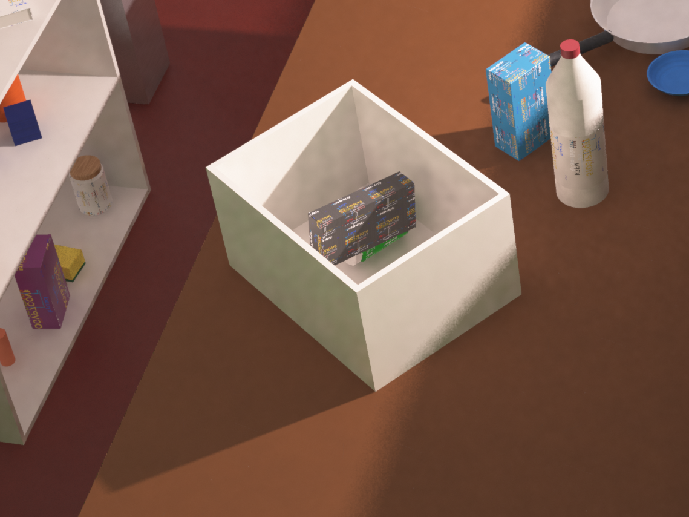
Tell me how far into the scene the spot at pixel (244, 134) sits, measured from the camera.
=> About 4.96 meters from the camera.
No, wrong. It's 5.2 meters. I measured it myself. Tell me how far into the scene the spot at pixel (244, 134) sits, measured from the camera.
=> 5.2 meters.
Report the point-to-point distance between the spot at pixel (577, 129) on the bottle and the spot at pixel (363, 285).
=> It comes to 0.52 meters.
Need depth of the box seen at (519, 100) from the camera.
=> That's 3.9 meters.
